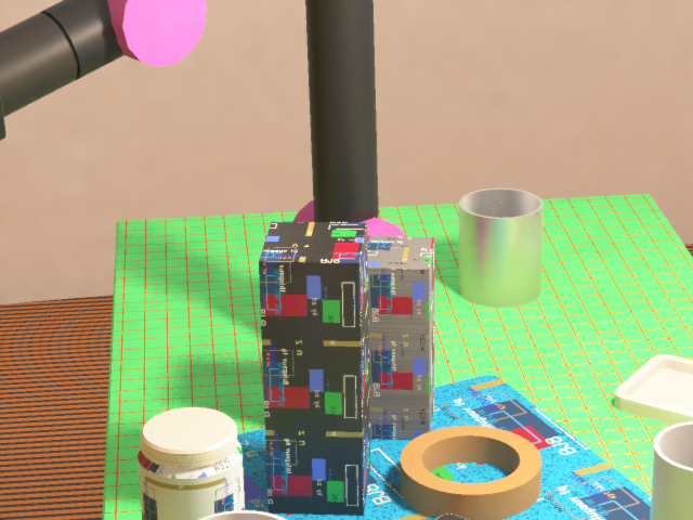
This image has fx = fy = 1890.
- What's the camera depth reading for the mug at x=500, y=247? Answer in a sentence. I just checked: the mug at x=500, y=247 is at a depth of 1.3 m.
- I'll go with the given 1.3 m.
